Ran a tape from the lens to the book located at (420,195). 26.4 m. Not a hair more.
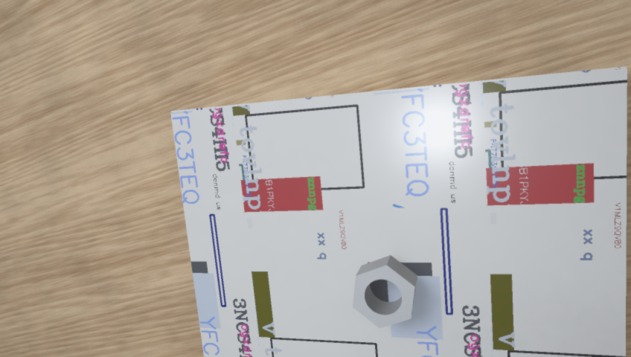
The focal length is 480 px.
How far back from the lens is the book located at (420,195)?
About 26.4 cm, going by the photo. Is 26.4 m a typo?
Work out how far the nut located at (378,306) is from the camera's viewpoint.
Estimated at 27.2 cm.
